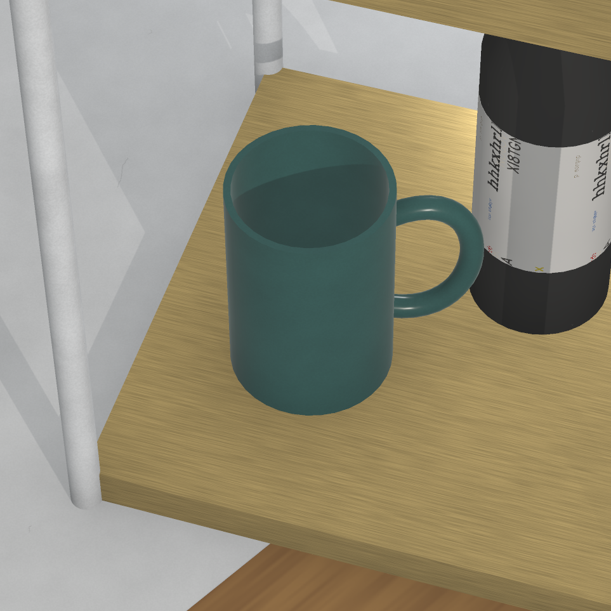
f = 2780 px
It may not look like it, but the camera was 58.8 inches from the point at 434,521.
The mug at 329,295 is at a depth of 57.6 inches.
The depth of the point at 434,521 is 58.8 inches.
